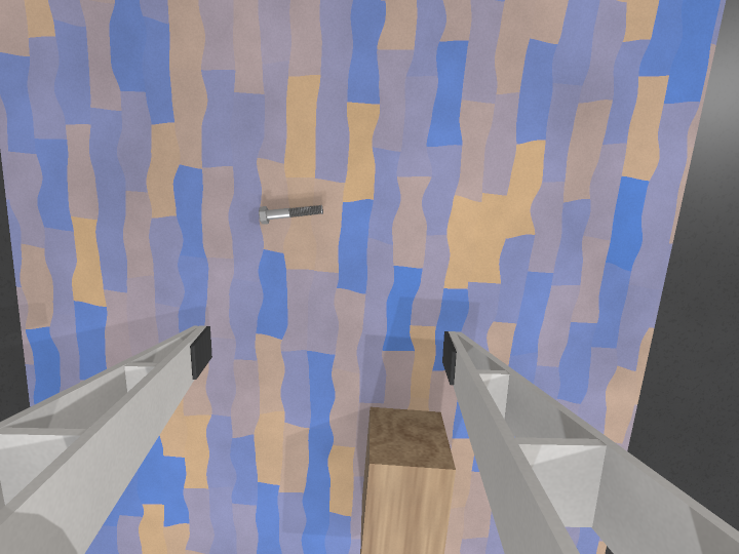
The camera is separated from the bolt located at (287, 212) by 0.249 metres.
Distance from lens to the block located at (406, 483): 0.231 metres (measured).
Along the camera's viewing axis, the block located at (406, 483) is 0.231 metres out.
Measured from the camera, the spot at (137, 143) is 0.244 metres away.
